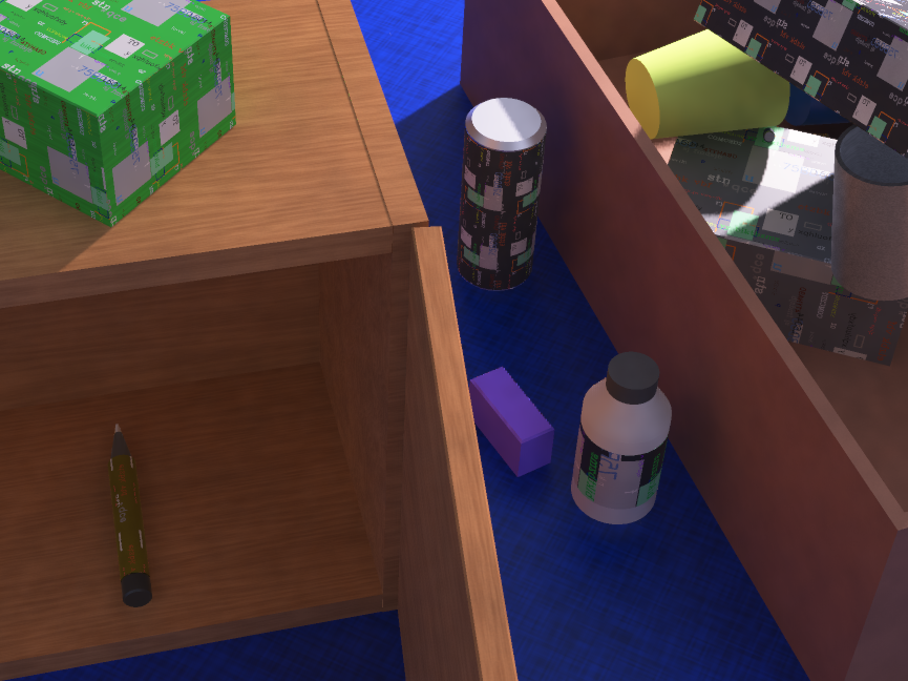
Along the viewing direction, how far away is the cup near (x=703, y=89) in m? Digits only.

1.187

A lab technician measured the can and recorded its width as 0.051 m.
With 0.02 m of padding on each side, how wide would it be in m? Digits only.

0.091

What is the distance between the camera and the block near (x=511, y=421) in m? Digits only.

1.095

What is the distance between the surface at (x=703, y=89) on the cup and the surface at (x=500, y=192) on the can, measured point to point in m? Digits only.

0.153

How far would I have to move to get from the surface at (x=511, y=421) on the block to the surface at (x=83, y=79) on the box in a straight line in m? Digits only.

0.409

